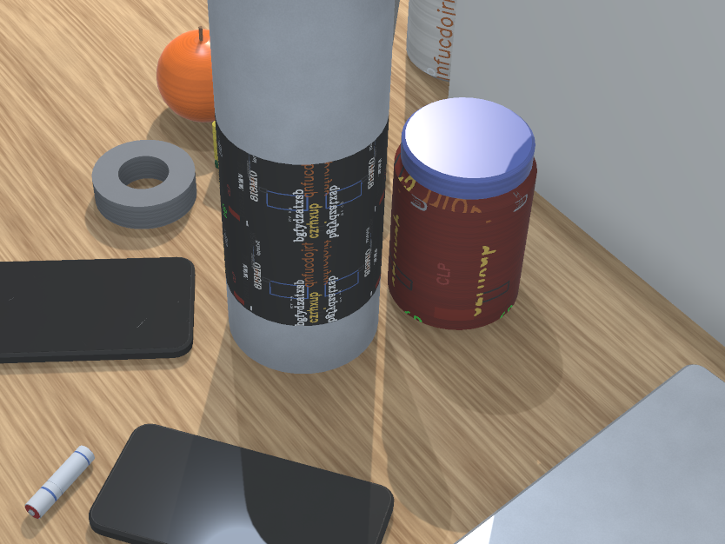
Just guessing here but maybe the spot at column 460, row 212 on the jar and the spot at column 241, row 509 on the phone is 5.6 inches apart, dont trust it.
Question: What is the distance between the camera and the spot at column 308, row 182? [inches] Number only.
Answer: 25.4

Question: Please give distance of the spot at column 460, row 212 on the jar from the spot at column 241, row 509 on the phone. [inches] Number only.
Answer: 7.6

